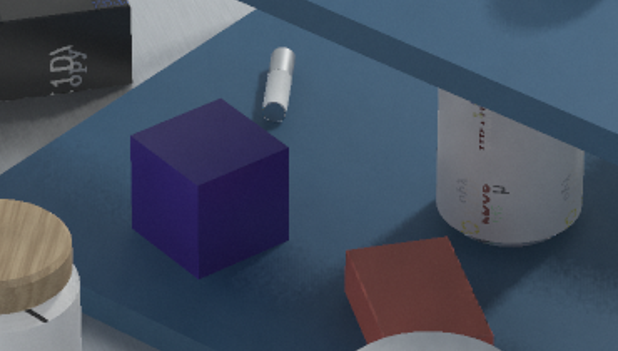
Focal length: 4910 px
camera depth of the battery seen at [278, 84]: 2.1 meters
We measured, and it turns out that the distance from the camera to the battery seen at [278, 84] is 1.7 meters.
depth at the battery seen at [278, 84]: 1.7 meters
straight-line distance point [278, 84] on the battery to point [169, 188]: 0.1 meters
